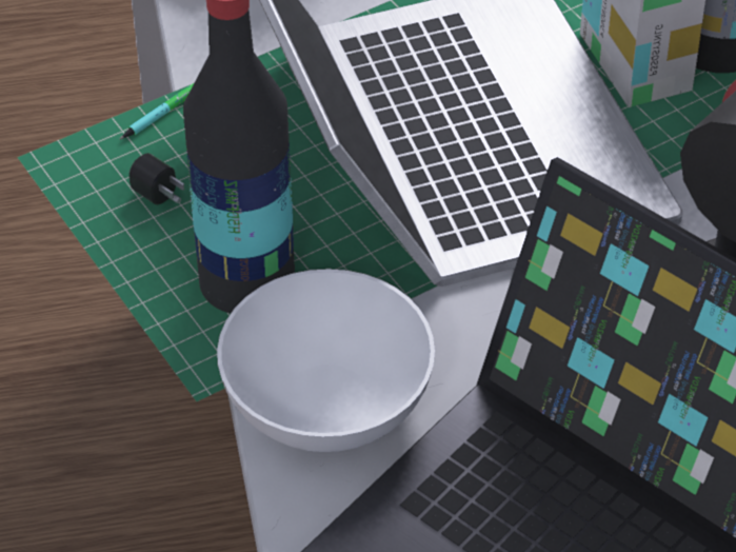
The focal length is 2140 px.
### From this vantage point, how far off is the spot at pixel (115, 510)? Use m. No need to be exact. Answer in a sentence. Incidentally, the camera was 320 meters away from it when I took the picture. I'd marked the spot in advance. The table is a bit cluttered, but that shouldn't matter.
320 meters can't be right. It looks like about 2.4 meters.

